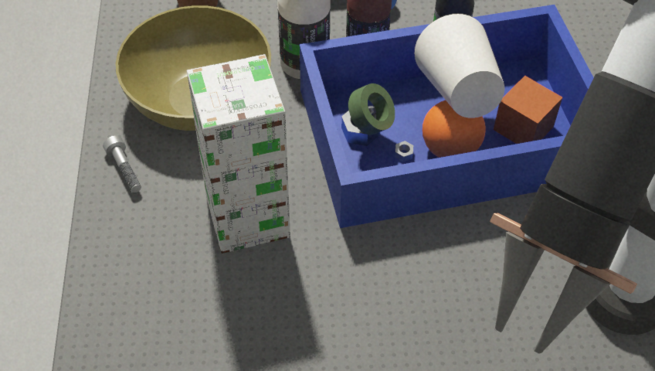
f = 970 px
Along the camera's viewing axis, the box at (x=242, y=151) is 87.7 centimeters out.
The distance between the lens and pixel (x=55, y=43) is 242.7 centimeters.
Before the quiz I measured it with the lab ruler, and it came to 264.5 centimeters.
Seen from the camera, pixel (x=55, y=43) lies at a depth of 264.5 centimeters.
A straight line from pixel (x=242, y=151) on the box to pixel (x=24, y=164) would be 158.5 centimeters long.
